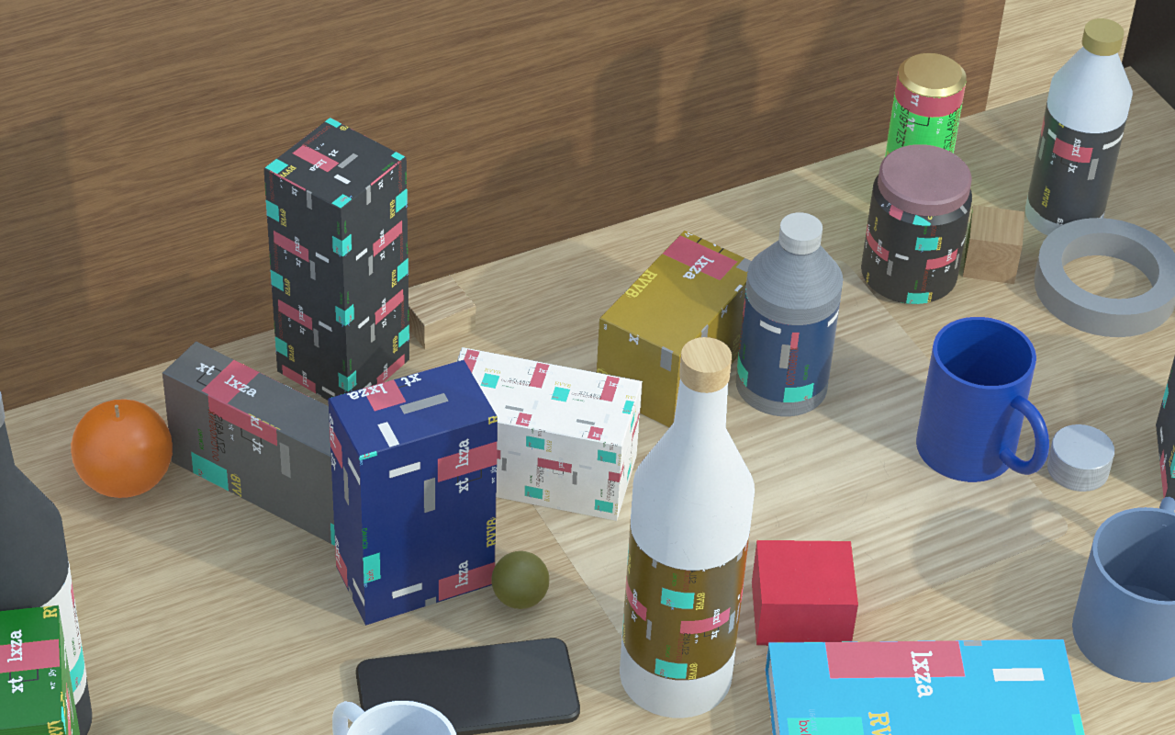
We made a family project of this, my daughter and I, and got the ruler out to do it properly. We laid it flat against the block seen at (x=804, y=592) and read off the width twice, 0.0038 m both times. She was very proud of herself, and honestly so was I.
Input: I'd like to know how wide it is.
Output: That 0.0038 m doesn't fit this picture. I'd estimate 0.07 m.
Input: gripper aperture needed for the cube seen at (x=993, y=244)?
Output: My estimate is 0.04 m.
